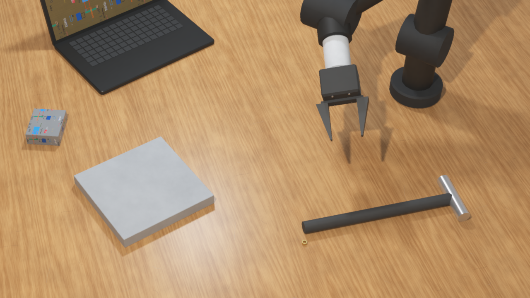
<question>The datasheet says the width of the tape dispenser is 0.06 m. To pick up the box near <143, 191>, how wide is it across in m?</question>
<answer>about 0.22 m</answer>
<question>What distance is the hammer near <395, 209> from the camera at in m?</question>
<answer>about 1.93 m</answer>
